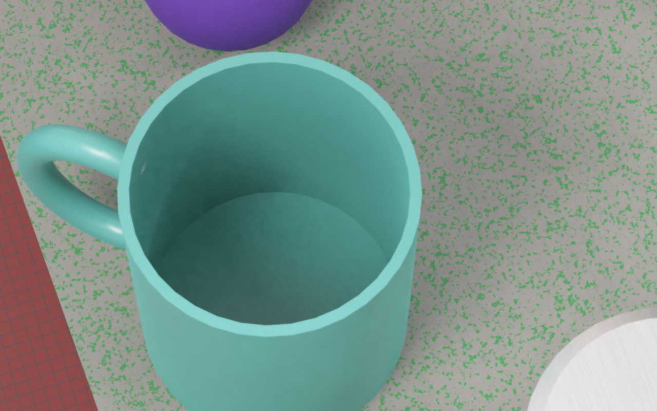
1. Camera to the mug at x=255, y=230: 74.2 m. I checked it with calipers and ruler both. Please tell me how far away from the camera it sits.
That 74.2 m doesn't fit this picture. I'd estimate 74.2 centimetres.
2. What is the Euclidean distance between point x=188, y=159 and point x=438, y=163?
roughly 9.2 centimetres
